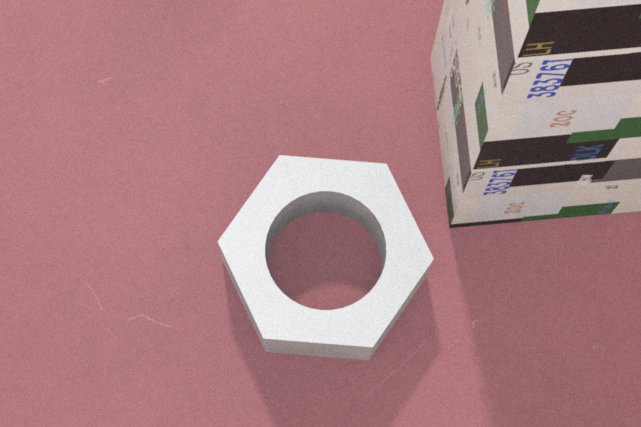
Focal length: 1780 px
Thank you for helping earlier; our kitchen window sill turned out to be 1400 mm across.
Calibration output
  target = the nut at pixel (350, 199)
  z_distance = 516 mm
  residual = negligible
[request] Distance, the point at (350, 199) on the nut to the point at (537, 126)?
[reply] about 100 mm
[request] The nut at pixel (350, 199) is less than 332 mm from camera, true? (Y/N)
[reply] N
